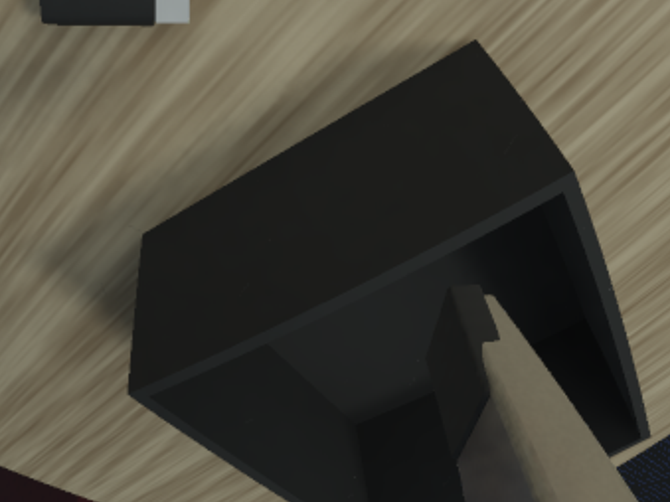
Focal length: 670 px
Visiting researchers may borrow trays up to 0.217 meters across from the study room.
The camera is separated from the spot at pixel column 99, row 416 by 0.301 meters.
